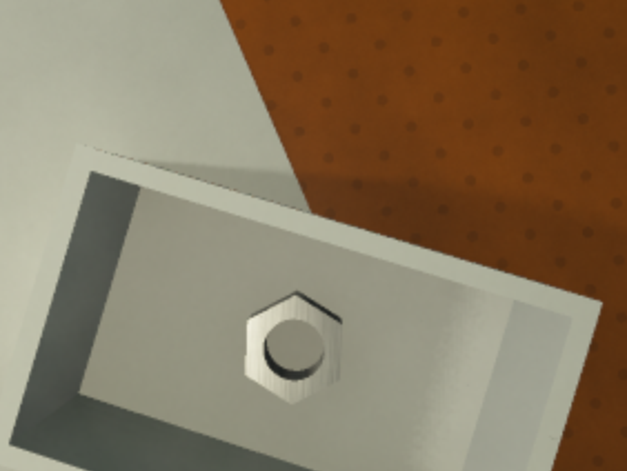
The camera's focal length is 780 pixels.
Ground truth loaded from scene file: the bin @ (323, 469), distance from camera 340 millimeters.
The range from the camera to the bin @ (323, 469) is 340 millimeters.
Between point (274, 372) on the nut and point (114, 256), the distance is 83 millimeters.
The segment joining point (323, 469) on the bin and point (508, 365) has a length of 90 millimeters.
